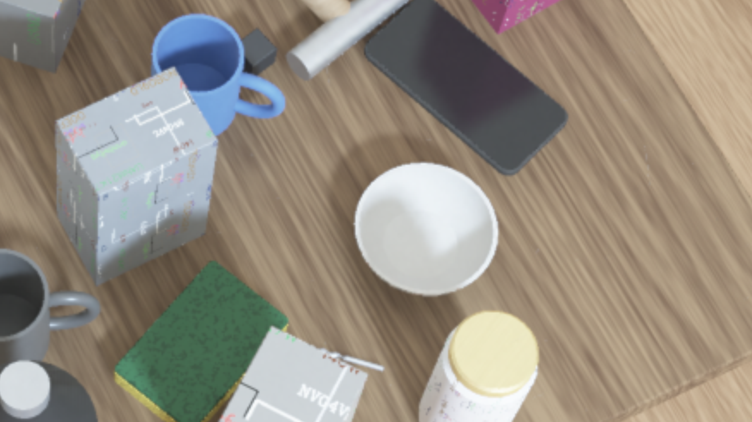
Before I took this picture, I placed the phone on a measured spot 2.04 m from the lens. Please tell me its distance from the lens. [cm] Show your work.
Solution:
Depth ~ 204.0 cm (your figure)
Answer: 204.0 cm
